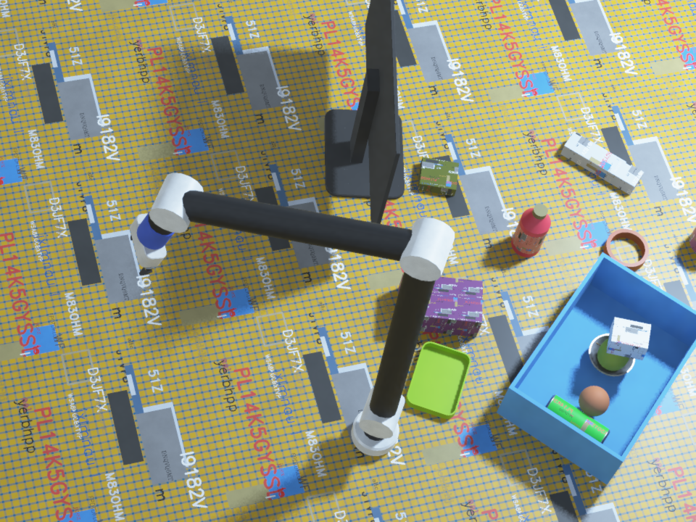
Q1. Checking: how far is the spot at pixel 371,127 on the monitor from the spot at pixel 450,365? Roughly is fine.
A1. Approx. 52cm.

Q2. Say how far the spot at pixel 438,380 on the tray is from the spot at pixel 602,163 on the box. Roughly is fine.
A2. Approx. 64cm.

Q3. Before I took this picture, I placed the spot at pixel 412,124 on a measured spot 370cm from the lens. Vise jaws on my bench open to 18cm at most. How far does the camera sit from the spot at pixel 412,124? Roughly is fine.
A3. 370cm.

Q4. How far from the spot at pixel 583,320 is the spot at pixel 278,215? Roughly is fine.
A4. Approx. 98cm.

